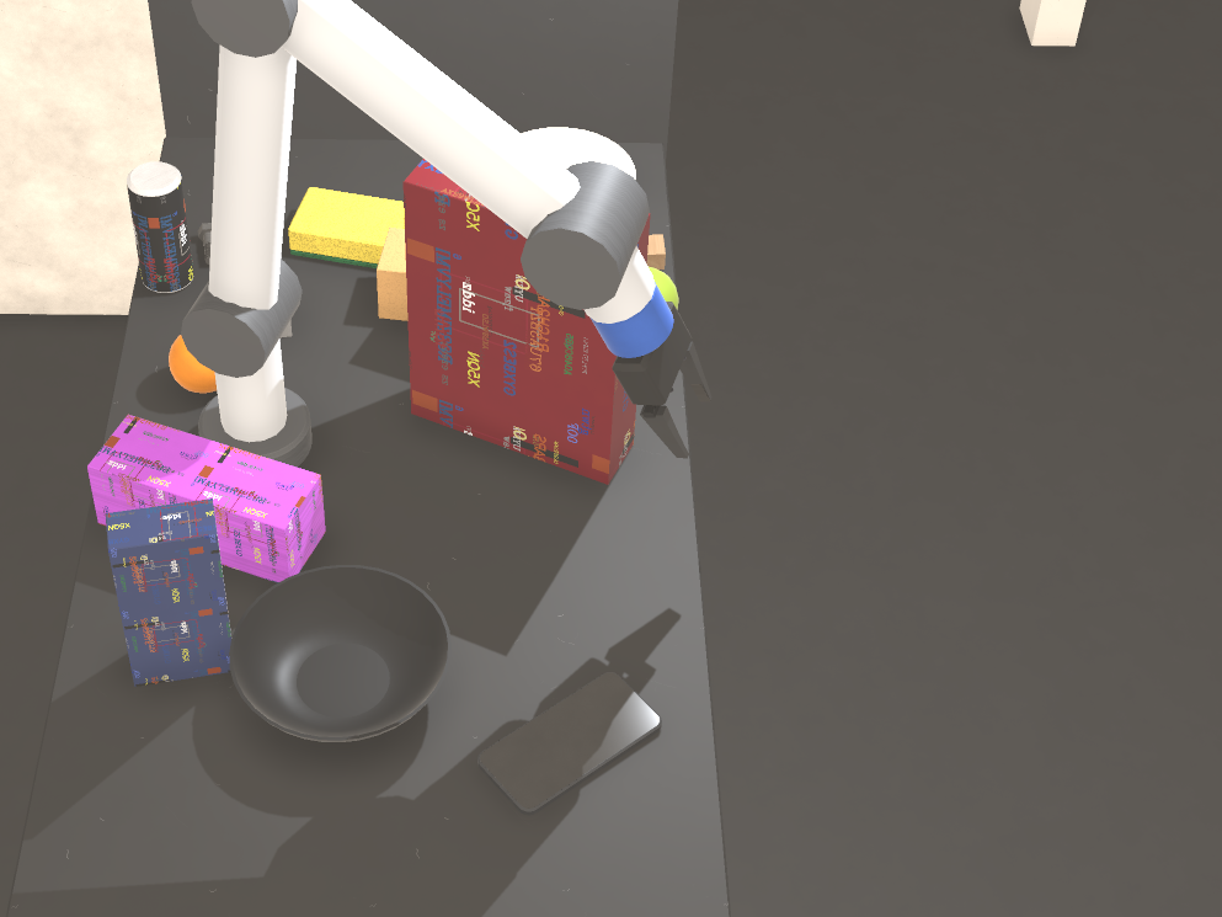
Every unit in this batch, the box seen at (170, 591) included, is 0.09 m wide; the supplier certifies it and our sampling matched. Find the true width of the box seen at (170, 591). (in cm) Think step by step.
Real size = 9.0 cm (as stated)
Answer: 9.0 cm
